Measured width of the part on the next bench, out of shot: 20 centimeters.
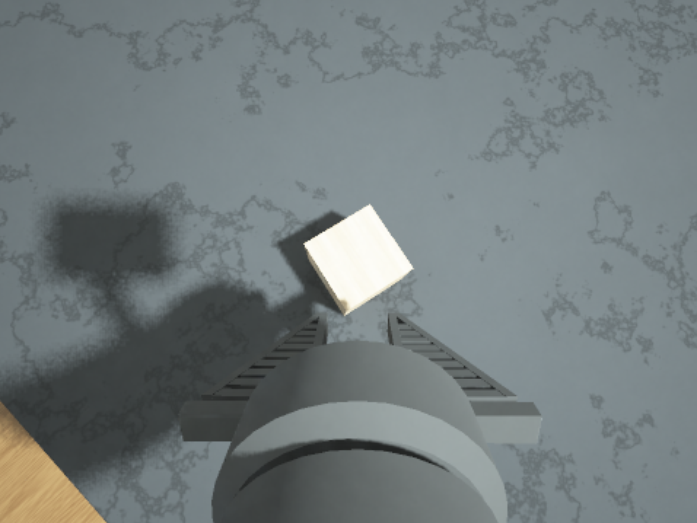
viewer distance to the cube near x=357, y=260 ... 19 centimeters
